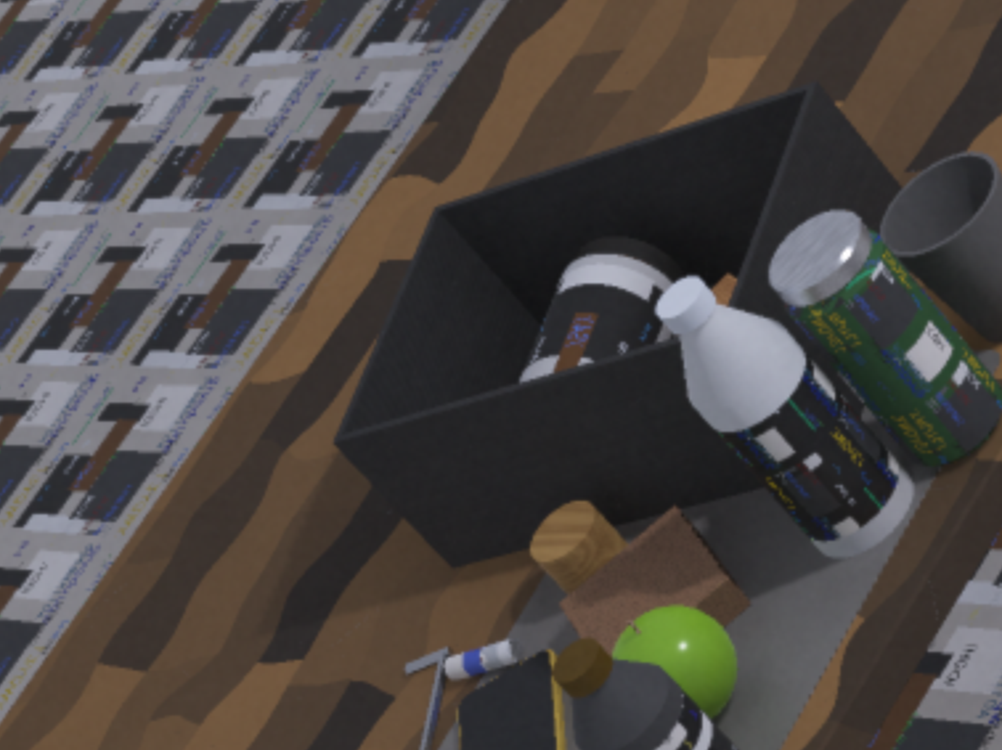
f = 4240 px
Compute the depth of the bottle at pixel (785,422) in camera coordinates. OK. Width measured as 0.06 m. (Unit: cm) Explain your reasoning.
True size = 6.0 cm (from the question)
Edges: (734, 449), (823, 373)
Apparent size = sqrt((823 - 734)**2 + (449 - 373)**2) = 117 px
Distance from the camera = focal length * true size / apparent size = 4240 * 6.0 / 117 = 217.4 cm
